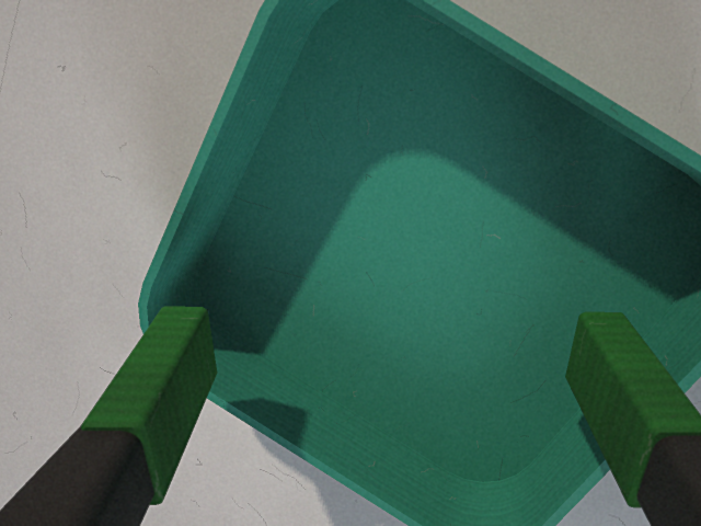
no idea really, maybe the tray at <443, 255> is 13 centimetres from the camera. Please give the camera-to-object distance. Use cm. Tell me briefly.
Looks like 11.5cm.

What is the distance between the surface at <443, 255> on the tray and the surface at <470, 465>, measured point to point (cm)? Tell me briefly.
Just about 5.4cm.

